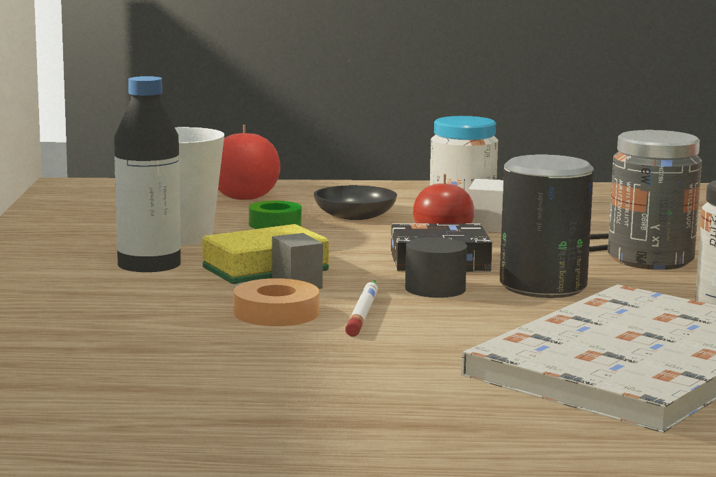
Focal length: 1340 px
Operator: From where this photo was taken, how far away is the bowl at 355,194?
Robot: ~1.451 meters
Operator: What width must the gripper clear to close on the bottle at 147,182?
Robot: ~0.057 meters
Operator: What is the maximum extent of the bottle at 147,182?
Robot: ~0.176 meters
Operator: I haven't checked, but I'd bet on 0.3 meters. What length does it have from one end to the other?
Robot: ~0.176 meters
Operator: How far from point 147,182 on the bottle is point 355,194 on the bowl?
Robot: ~0.33 meters
